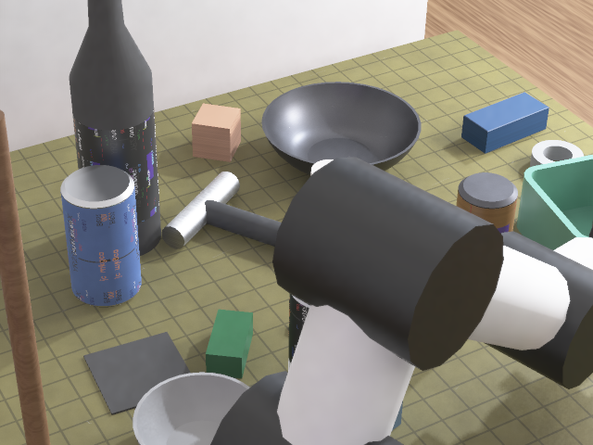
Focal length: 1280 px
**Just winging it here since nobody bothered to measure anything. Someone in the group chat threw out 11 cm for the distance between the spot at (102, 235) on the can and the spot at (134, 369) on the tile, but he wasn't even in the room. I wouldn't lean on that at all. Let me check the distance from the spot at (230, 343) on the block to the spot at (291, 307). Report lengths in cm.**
10.1 cm

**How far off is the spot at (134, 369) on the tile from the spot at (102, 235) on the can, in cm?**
12.4 cm

